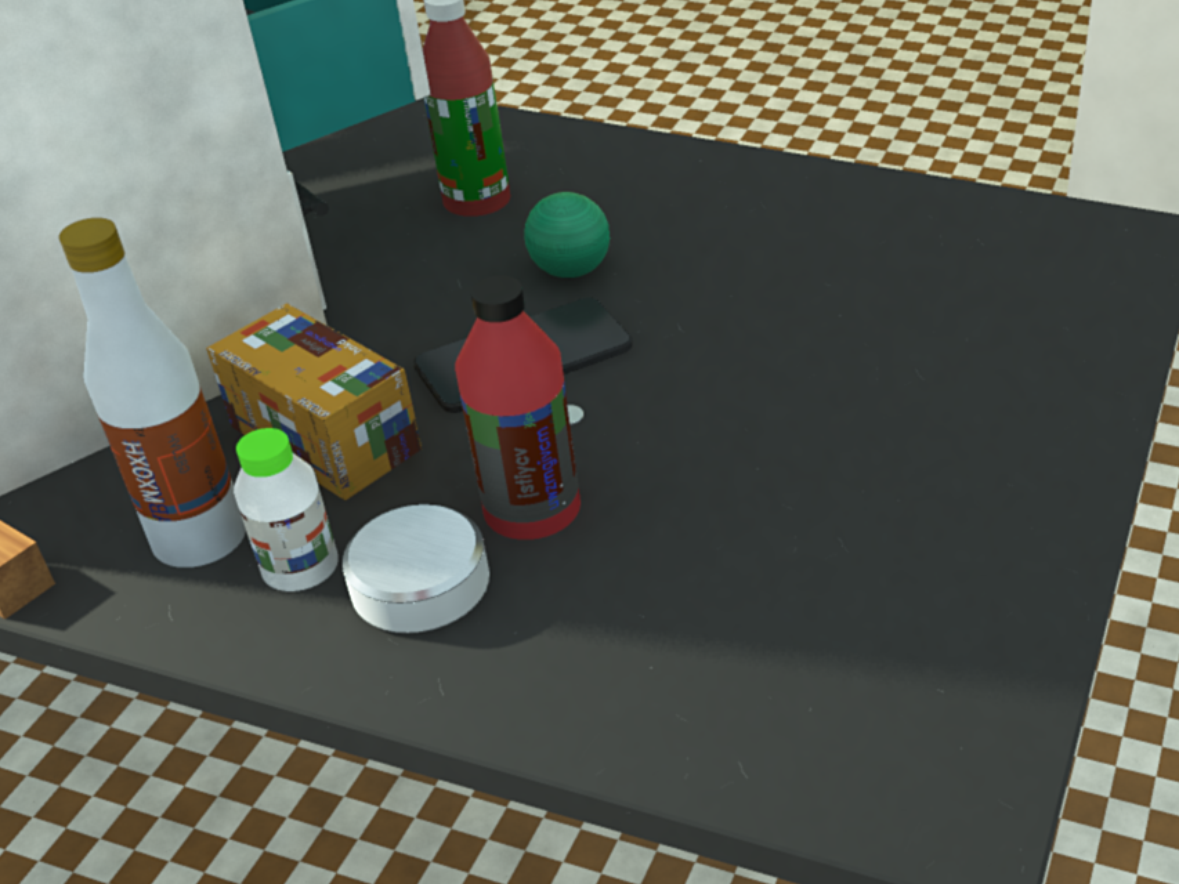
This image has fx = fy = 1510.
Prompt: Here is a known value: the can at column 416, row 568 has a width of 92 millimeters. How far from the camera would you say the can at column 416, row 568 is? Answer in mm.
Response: The depth is 1022 mm.

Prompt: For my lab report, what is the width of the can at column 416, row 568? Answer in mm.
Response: That's given as 92 mm.

